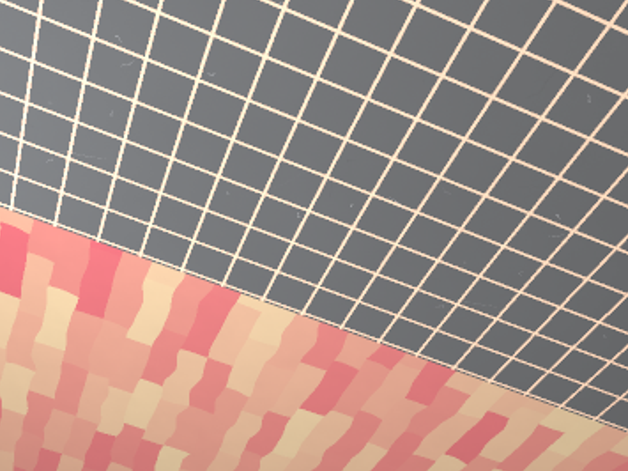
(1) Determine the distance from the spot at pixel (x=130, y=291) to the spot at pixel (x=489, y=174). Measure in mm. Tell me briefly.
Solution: ~1196 mm
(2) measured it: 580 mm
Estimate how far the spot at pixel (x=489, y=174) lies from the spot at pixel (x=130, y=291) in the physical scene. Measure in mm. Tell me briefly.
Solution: No need to estimate: it's 580 mm.
